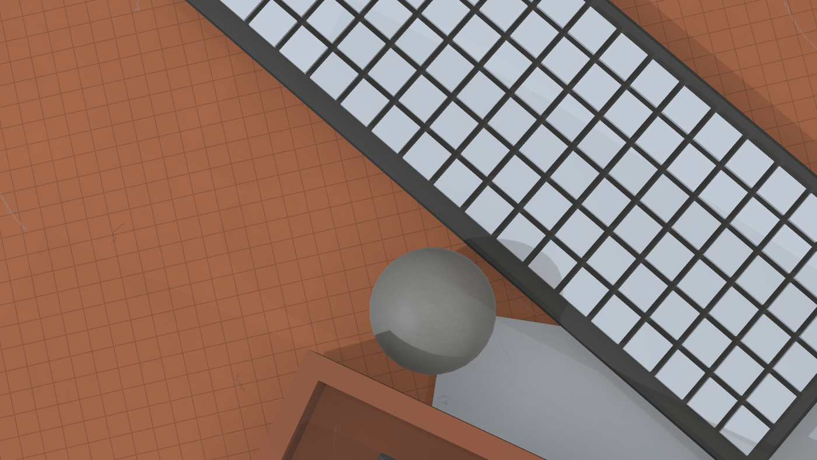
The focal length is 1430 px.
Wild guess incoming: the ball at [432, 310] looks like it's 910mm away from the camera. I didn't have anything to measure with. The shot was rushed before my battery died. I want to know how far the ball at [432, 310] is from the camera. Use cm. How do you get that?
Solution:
True span ≈ 5.5 cm
Endpoints: (369, 311), (495, 311)
Span in the image = 495 − 369 = 126 px
Distance = focal length × true span / span in the image = 1430 × 5.5 / 126 = 62.4 cm
